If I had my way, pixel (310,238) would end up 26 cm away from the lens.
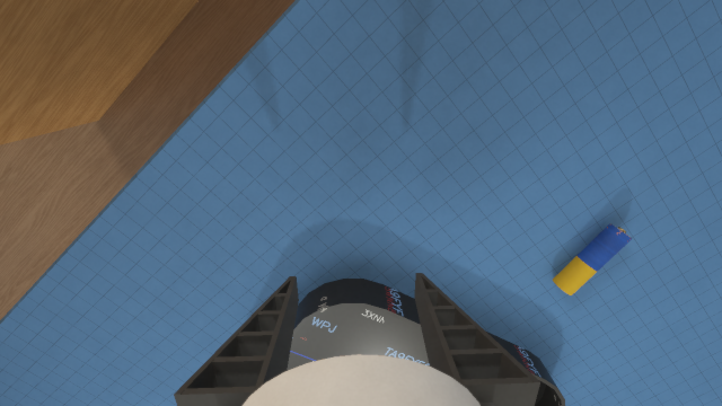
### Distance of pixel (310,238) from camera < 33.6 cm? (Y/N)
Y

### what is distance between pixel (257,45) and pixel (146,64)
84.7 cm

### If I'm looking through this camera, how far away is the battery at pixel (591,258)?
21.5 cm

